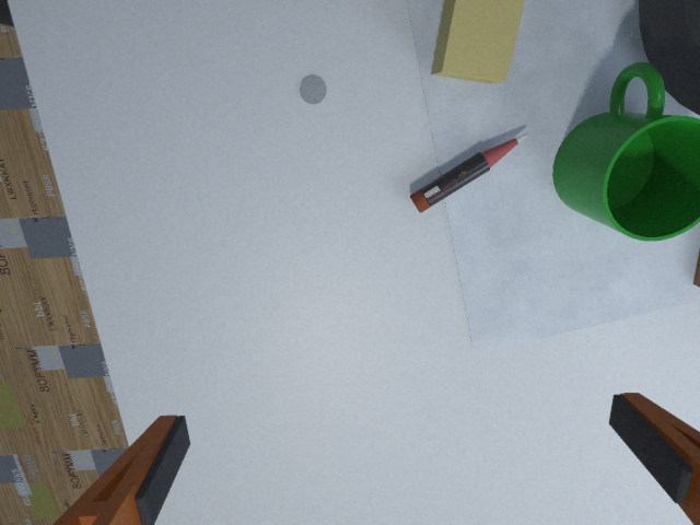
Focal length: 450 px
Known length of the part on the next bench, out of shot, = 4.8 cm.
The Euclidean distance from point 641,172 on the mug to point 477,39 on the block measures 19.5 cm.
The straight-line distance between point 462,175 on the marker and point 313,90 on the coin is 14 cm.
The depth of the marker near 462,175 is 37.8 cm.
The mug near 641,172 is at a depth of 39.5 cm.
